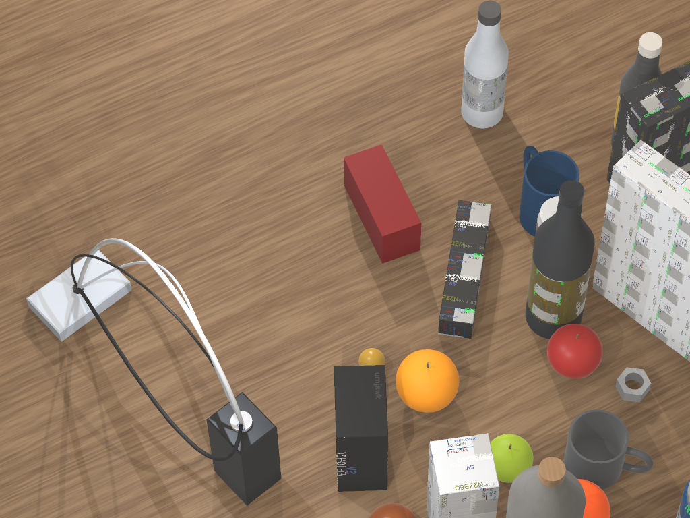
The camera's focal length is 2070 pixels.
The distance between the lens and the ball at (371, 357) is 8.9 feet.
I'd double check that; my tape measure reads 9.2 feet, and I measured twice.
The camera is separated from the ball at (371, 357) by 9.2 feet.
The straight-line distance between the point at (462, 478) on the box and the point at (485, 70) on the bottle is 2.2 feet.
